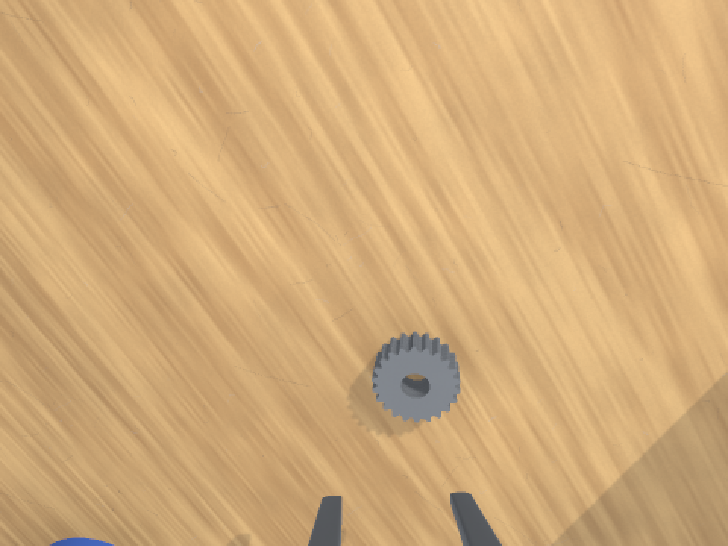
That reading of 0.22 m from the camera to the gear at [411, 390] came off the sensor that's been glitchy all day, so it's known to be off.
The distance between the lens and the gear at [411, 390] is 0.19 m.
